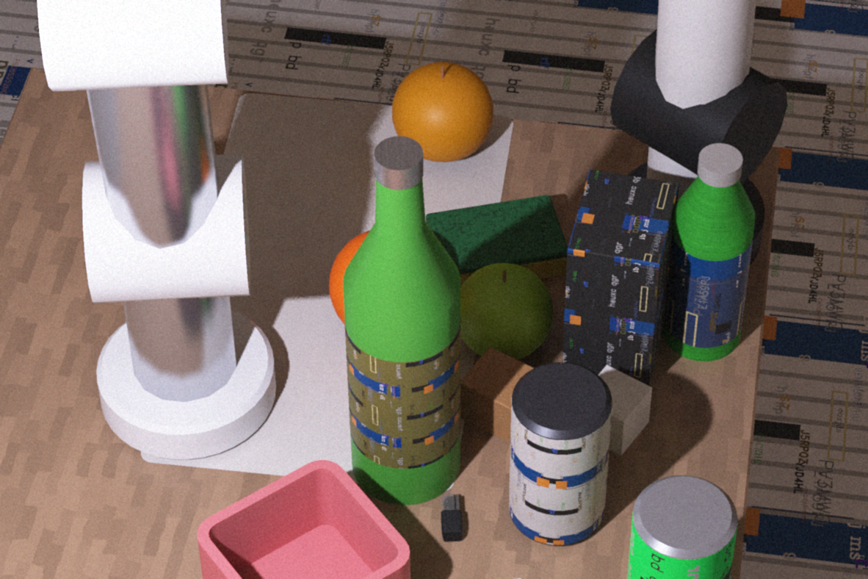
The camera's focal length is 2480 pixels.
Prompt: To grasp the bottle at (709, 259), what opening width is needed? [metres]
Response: 0.06 m.

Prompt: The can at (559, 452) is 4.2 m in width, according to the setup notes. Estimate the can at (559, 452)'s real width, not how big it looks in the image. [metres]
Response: It looks closer to 0.06 m, so I'd double-check that 4.2 m.

